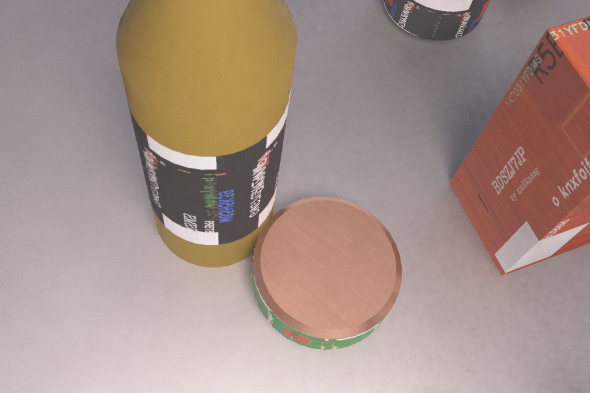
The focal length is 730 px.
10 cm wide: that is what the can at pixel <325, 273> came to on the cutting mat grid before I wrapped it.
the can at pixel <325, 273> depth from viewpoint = 49 cm
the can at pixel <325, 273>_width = 10 cm
